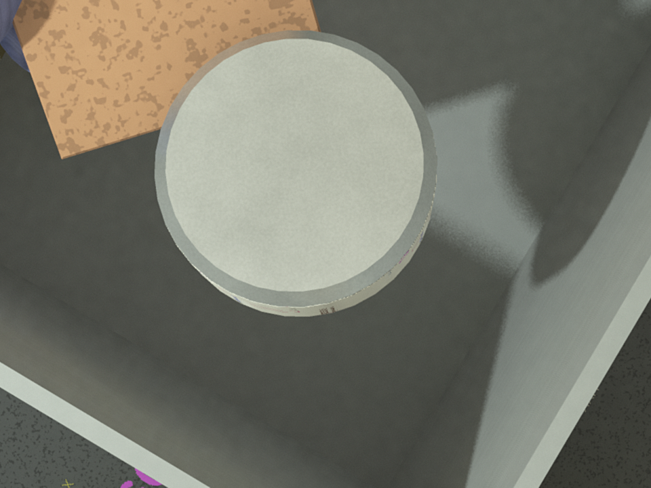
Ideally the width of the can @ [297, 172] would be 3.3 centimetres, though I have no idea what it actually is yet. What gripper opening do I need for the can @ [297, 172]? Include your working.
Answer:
Depth ≈ 41.1 cm
Endpoints: (154, 173), (436, 173)
Span in pixels = 436 − 154 = 282 px
Focal length ≈ 1380 px
Physical span = depth × span in pixels ÷ focal length = 41.1 × 282 ÷ 1380 = 8.4 cm
